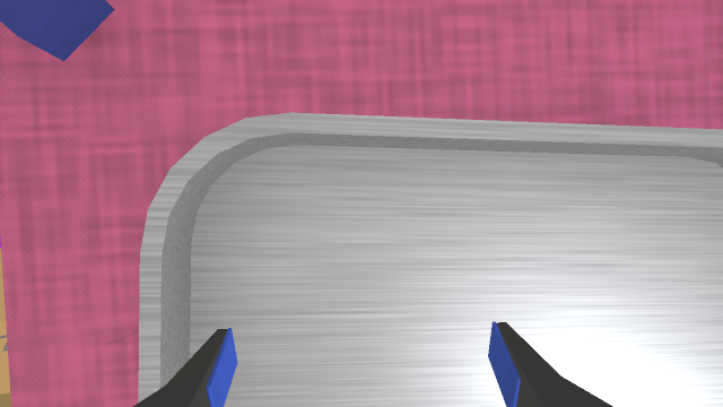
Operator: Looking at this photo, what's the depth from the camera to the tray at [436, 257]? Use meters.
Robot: about 0.218 m
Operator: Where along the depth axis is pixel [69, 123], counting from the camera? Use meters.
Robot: about 0.201 m
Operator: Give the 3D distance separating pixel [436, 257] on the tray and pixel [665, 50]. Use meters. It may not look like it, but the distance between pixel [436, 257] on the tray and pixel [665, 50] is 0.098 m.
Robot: 0.098 m
